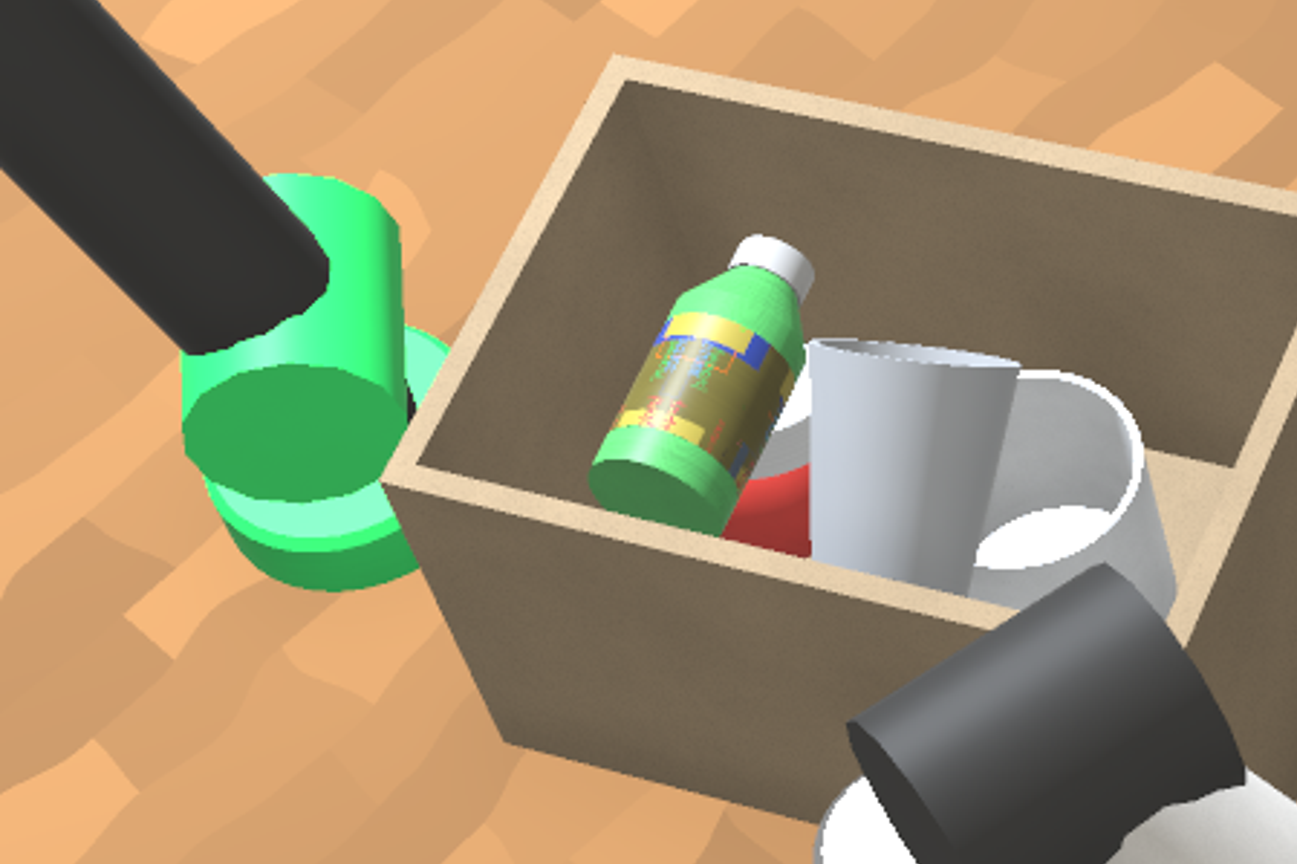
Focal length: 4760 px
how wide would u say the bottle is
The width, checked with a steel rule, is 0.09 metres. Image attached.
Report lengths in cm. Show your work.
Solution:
Actual span = 9.0 cm, as given
No estimate is needed, so the answer is 9.0 cm.
